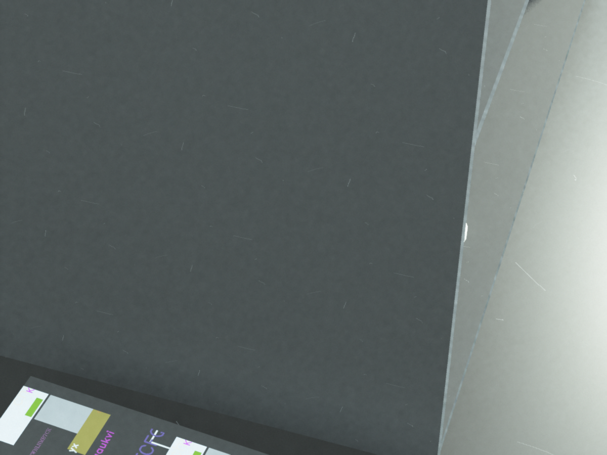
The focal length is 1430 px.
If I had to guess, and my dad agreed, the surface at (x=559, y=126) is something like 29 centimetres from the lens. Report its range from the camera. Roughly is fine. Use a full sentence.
The camera sees the surface at (x=559, y=126) at a depth of 75 centimetres.
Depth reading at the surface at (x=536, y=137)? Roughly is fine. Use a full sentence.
The camera sees the surface at (x=536, y=137) at a depth of 73 centimetres.
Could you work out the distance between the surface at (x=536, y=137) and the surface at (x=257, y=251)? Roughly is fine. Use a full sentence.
The segment joining the surface at (x=536, y=137) and the surface at (x=257, y=251) has a length of 24 centimetres.
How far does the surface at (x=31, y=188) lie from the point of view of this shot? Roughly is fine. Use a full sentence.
The z-distance from the camera to the surface at (x=31, y=188) is 55 centimetres.
